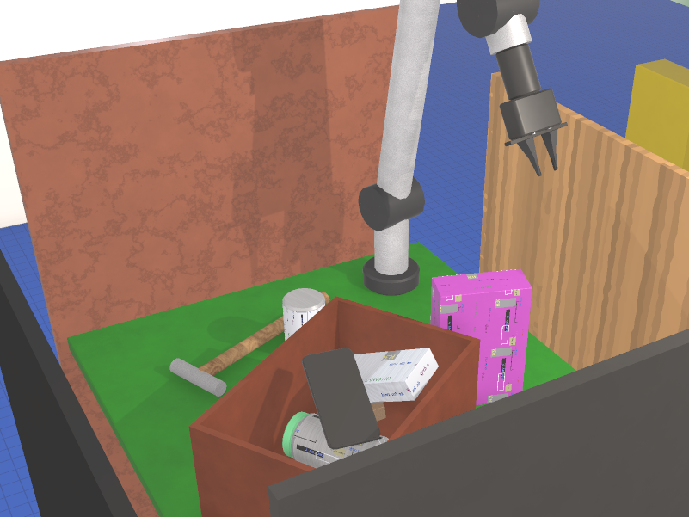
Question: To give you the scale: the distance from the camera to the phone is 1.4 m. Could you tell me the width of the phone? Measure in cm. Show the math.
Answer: Depth ~ 140.0 cm (your figure)
Opposite edges: (315, 406), (365, 390)
Size in pixels = sqrt((365 - 315)**2 + (406 - 390)**2) = 52 px
Focal length ~ 980 px
Actual size = depth * size in pixels / focal length = 140.0 * 52 / 980 = 7.4 cm
